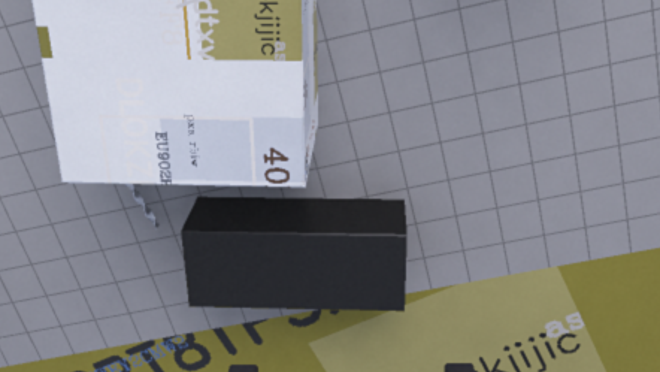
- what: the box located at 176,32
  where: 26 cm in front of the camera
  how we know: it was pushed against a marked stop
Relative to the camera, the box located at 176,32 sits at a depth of 26 cm.
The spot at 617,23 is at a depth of 32 cm.
